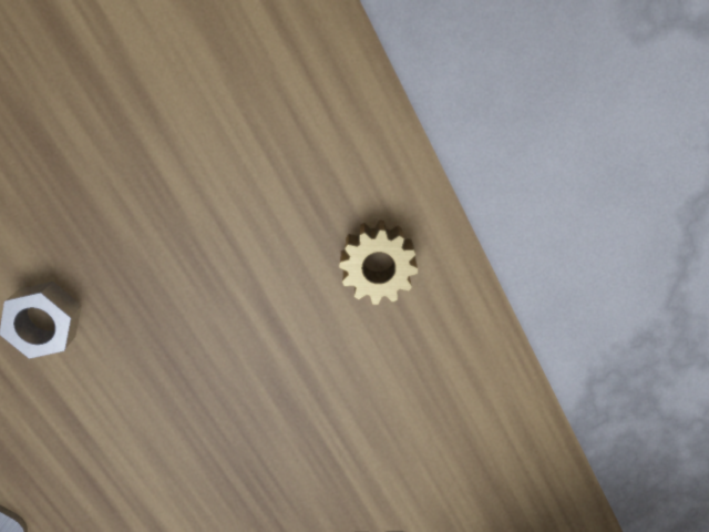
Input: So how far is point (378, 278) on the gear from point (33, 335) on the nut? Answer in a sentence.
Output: A string stretched from point (378, 278) on the gear to point (33, 335) on the nut would measure 10.8 cm.
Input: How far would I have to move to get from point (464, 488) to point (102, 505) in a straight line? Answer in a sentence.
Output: Going straight from point (464, 488) to point (102, 505) covers 12.5 cm.
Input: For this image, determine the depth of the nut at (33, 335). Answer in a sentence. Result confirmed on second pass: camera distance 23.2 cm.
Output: Along the camera's viewing axis, the nut at (33, 335) is 23.2 cm out.
